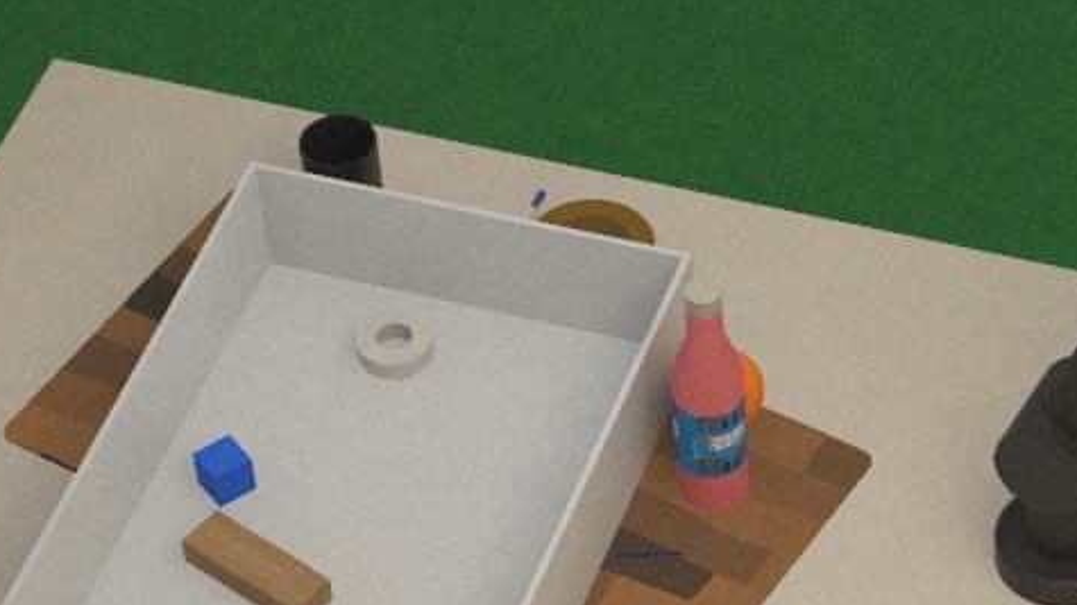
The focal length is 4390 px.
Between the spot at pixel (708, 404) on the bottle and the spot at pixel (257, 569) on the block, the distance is 1.3 ft.
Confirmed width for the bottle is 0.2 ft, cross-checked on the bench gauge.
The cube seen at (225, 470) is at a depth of 12.4 ft.
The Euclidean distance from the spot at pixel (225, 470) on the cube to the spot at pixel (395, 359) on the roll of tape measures 0.7 ft.
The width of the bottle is 0.2 ft.
